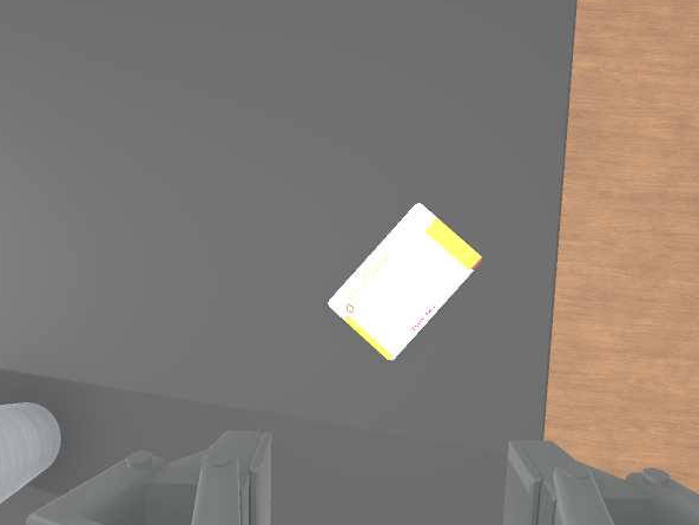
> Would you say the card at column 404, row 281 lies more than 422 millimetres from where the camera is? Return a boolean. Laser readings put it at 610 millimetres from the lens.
True
